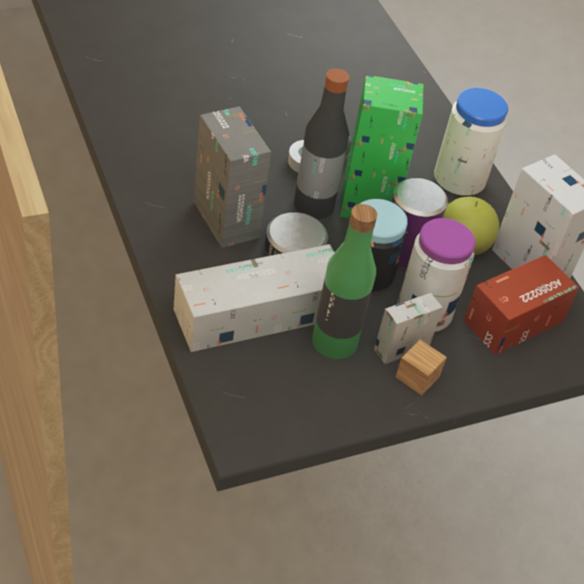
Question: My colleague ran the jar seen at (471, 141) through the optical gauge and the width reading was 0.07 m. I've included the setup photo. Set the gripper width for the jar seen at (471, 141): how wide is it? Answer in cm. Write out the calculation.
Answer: Physical size = 7.0 cm (your figure)
No estimate is needed, so the answer is 7.0 cm.
